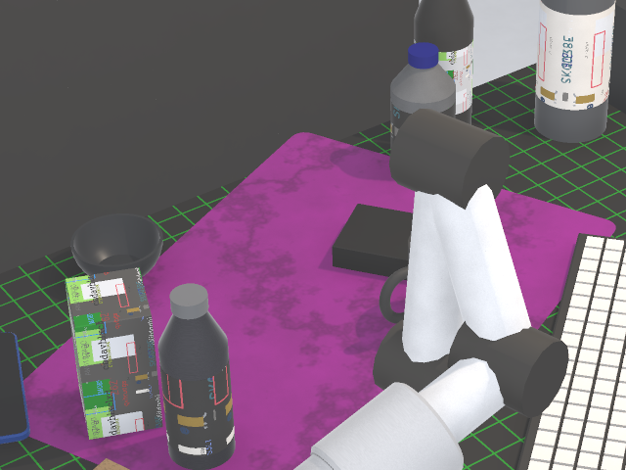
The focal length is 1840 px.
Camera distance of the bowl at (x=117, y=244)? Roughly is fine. 6 ft
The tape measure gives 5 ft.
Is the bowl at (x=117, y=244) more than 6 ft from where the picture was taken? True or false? false
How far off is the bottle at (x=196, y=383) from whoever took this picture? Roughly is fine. 4 ft
